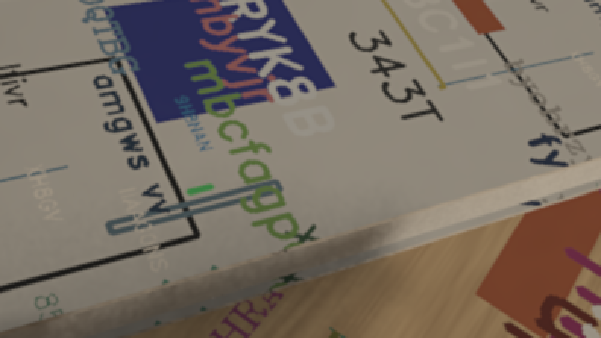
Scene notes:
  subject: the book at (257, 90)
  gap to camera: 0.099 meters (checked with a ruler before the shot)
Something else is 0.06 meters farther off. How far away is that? 0.159 meters.
